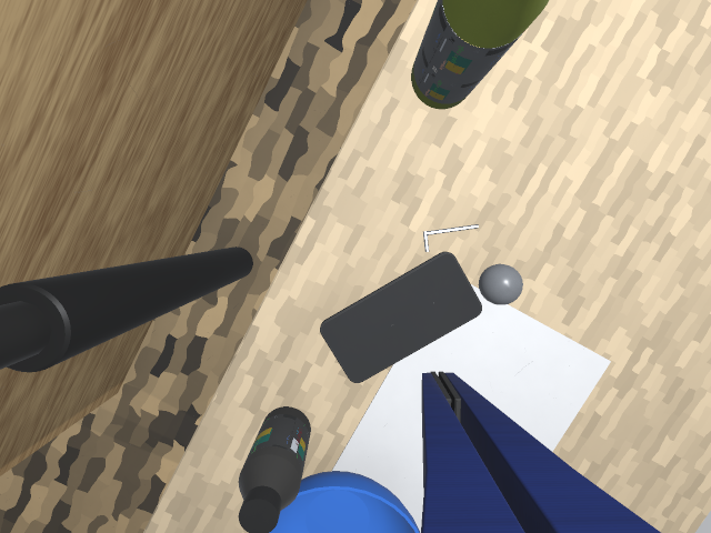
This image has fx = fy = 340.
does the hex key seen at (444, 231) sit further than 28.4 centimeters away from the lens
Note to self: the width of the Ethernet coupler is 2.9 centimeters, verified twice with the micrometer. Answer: Yes
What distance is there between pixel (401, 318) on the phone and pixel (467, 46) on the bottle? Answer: Approximately 23.3 centimeters.
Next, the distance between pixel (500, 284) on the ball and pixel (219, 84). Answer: It comes to 68.4 centimeters.
